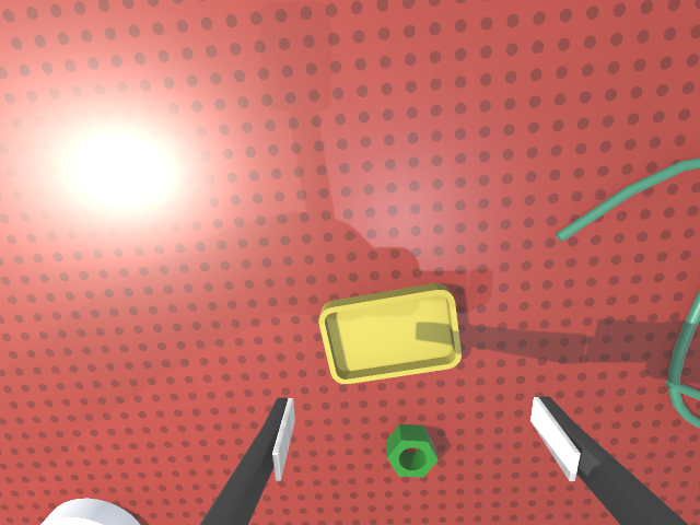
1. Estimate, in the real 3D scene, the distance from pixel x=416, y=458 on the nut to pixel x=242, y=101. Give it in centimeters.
27.9cm.
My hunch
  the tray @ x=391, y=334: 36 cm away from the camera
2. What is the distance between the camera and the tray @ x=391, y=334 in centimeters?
25.3cm.
